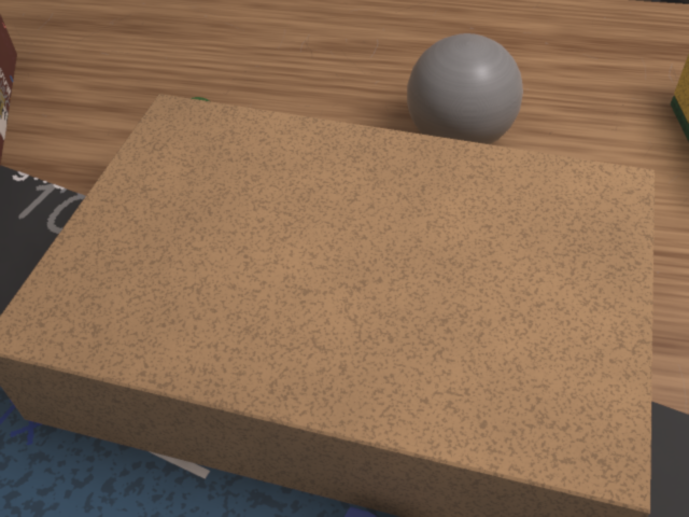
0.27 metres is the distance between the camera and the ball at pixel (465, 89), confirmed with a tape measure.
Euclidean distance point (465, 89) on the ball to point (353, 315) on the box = 0.11 metres
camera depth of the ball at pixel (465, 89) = 0.27 metres
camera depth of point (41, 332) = 0.2 metres
